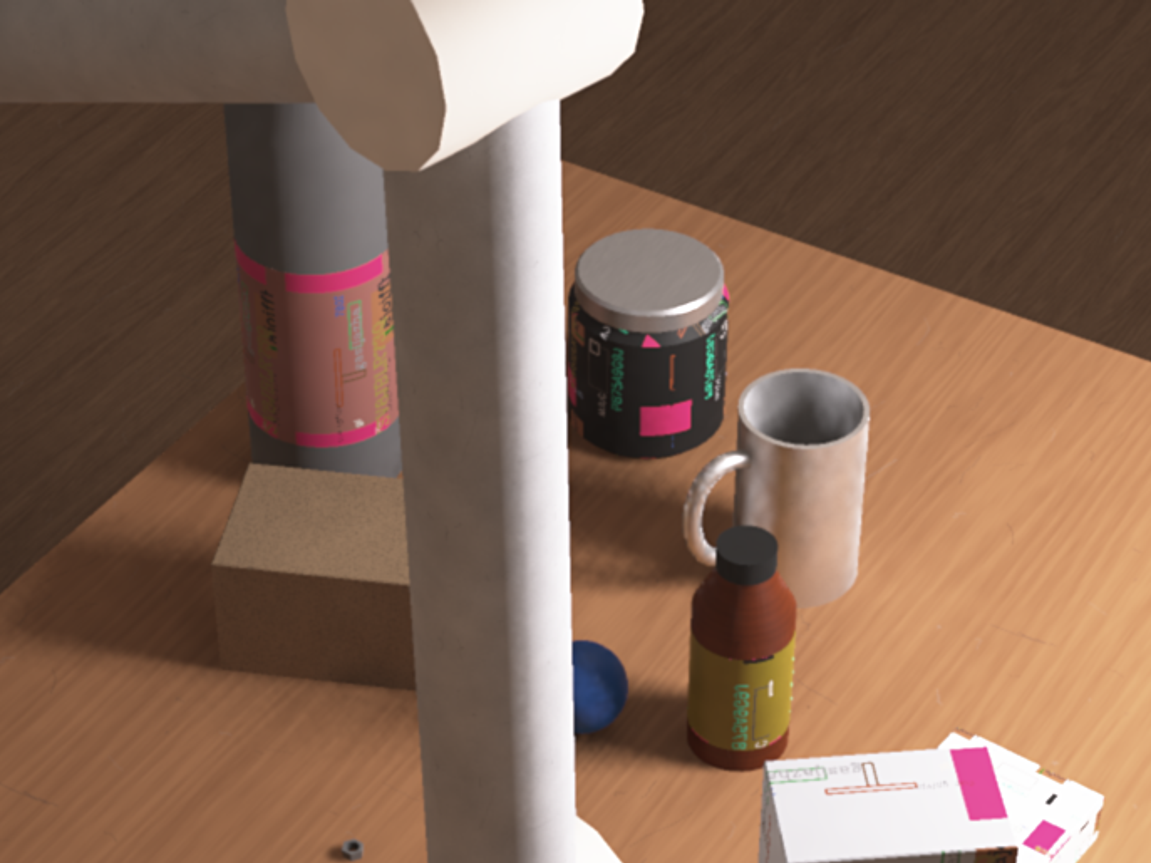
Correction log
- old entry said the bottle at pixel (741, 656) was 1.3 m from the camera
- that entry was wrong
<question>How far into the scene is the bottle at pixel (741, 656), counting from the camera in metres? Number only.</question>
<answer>1.54</answer>
